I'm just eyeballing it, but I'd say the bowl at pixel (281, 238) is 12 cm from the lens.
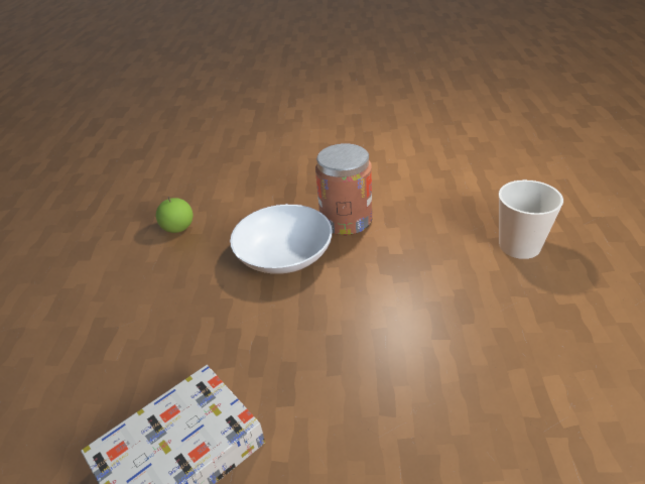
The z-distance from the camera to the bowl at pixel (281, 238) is 84.3 cm.
